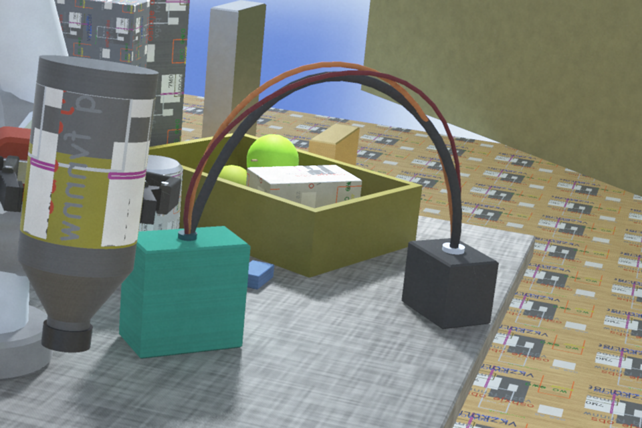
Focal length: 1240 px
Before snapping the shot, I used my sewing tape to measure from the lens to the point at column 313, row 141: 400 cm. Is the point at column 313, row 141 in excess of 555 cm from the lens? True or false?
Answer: False.
